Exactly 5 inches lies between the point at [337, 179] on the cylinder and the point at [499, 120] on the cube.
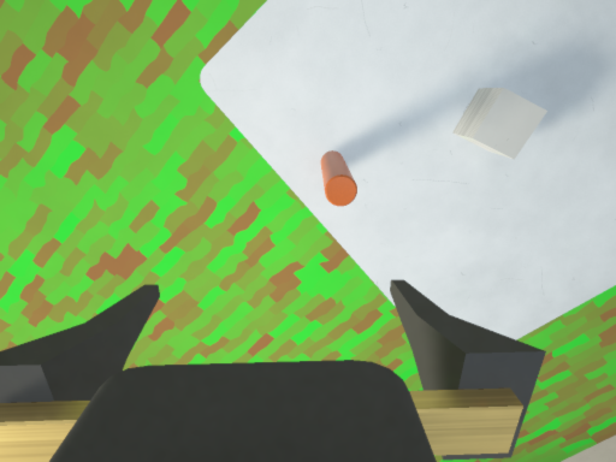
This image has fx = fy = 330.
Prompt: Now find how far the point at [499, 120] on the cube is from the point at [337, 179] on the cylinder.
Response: 5 inches

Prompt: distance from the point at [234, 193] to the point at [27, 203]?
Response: 7.1 inches

